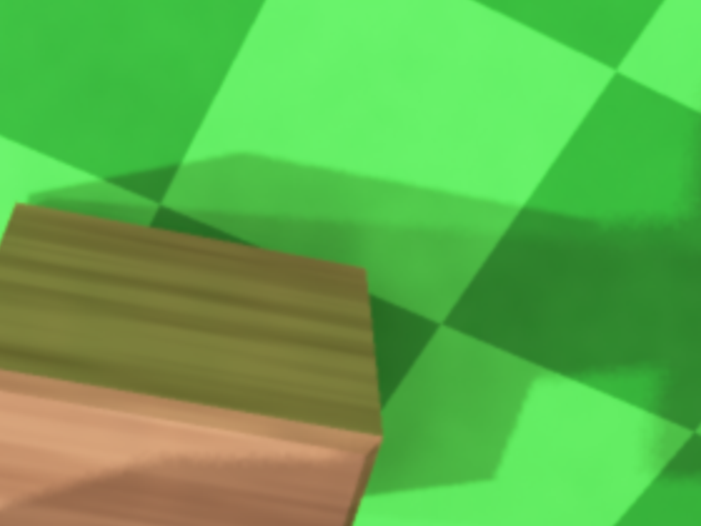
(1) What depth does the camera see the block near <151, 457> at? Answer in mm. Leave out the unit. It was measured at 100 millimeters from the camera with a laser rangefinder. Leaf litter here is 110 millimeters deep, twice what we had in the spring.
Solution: 100
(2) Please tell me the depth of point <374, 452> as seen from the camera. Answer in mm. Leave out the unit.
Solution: 102
